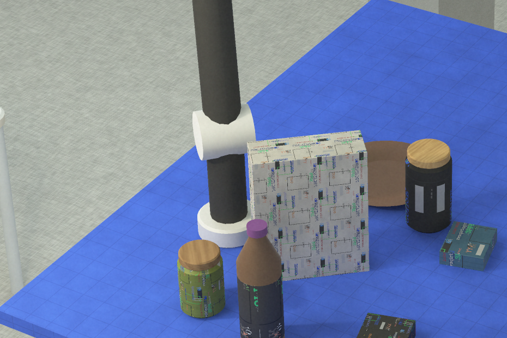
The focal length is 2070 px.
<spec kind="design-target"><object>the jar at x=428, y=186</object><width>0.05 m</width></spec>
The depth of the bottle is 2.99 m.
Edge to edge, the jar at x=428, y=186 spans 0.07 m.
